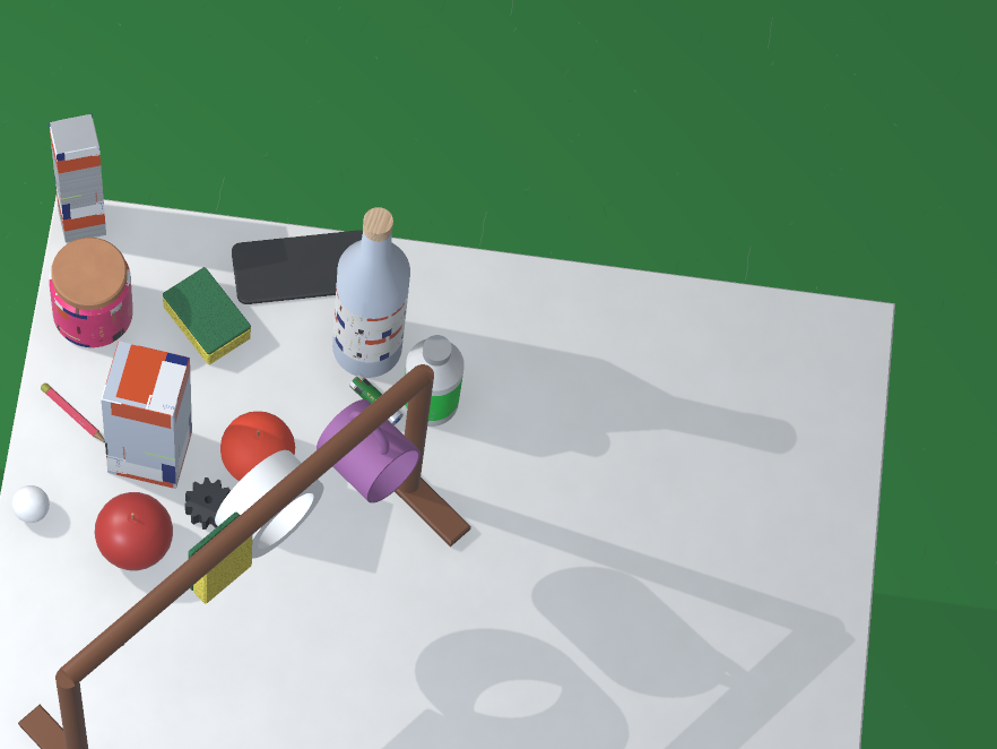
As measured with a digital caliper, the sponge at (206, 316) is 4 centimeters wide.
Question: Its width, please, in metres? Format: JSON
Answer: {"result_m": 0.04}

